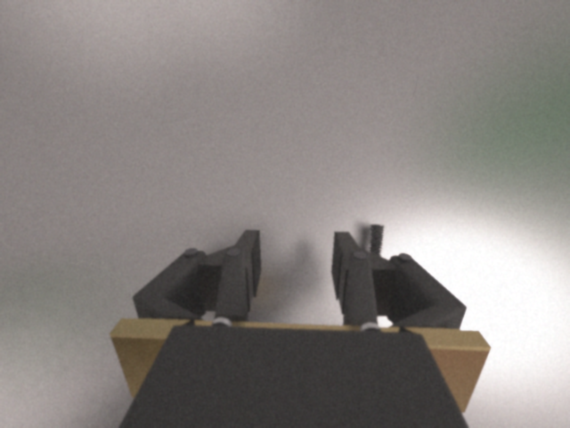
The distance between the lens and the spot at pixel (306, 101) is 6.3 inches.
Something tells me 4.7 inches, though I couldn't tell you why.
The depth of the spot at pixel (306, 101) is 6.3 inches.
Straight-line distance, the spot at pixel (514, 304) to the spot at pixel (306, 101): 6.7 inches.
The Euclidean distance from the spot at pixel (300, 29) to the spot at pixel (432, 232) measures 5.6 inches.
